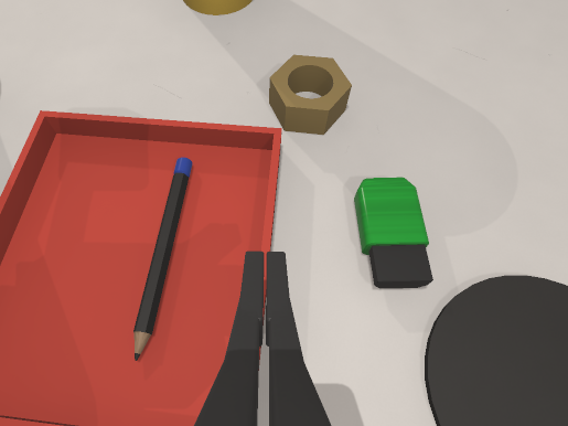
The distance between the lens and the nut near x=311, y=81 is 0.237 metres.
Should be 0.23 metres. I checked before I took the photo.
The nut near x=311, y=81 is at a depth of 0.23 metres.
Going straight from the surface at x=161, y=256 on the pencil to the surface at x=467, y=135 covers 0.171 metres.
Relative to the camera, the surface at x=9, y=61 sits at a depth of 0.24 metres.
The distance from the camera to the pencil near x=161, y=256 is 0.176 metres.
